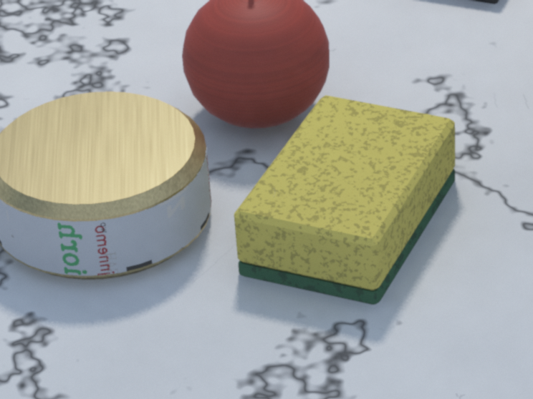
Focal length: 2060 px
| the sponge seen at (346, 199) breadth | 62 millimetres |
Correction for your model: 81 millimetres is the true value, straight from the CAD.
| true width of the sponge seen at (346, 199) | 81 millimetres |
